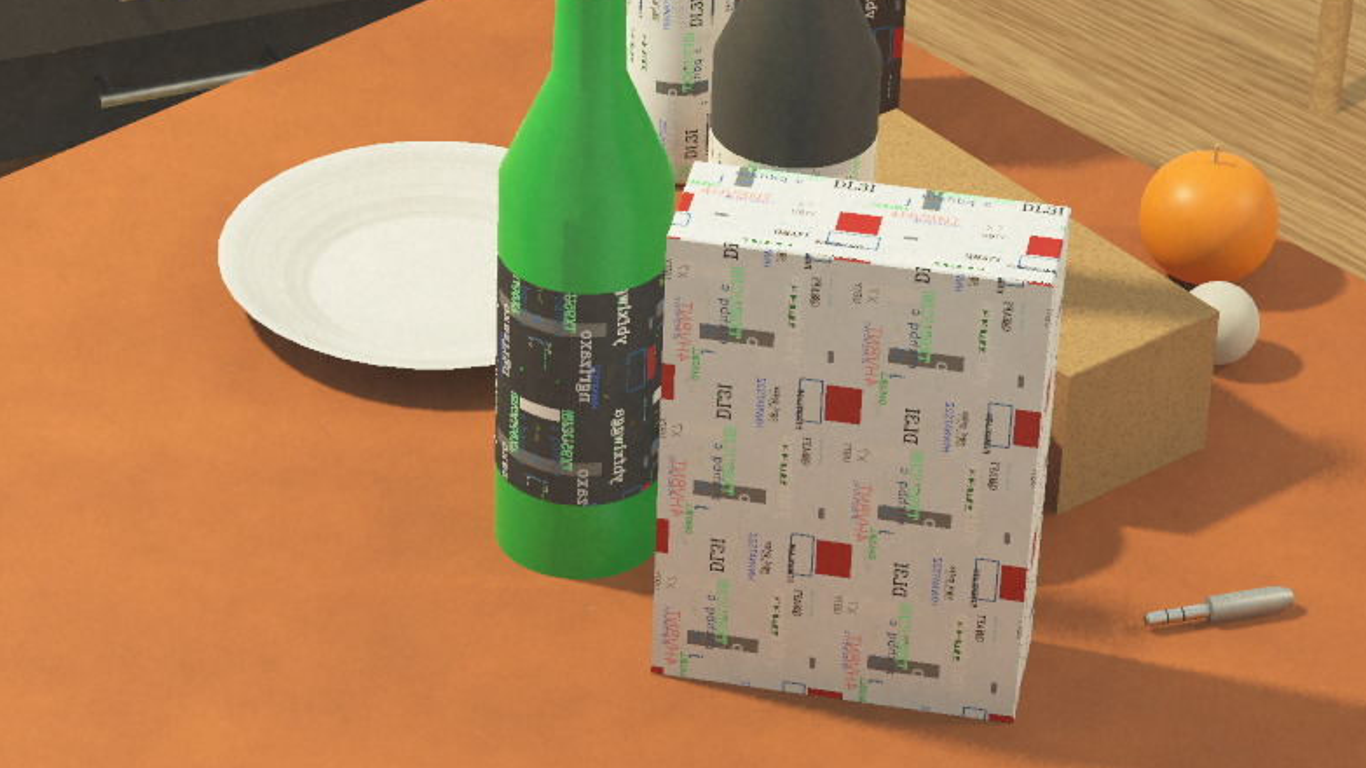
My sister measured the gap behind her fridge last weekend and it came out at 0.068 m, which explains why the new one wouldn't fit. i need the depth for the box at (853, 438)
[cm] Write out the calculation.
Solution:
Actual size ≈ 16.1 cm
Opposite edges: (660, 424), (1047, 460)
Size in pixels = √((1047 − 660)² + (460 − 424)²) = 389 px
Focal length ≈ 4600 px
Depth = focal length × actual size / size in pixels = 4600 × 16.1 / 389 = 190.4 cm
